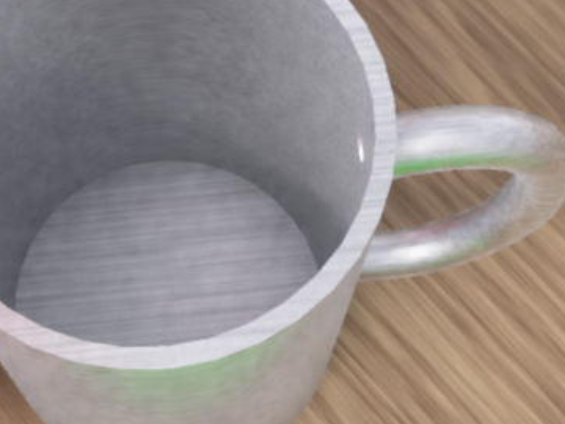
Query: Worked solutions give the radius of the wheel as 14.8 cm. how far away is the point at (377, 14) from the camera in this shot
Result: Its depth is about 29.8 cm.
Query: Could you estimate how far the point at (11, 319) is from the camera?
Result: It's 16.9 cm away.
